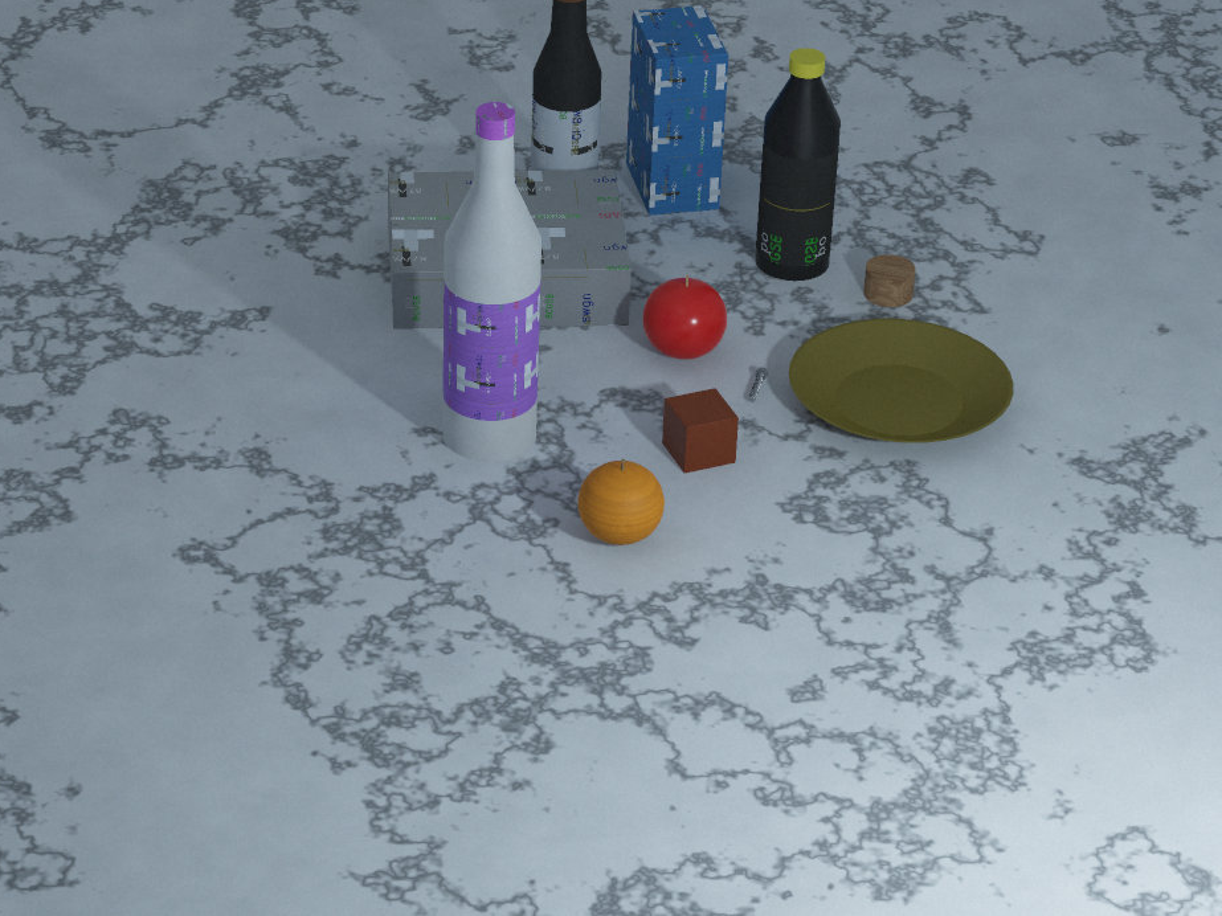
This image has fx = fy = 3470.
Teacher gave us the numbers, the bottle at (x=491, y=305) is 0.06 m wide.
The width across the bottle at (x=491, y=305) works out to 0.06 m.
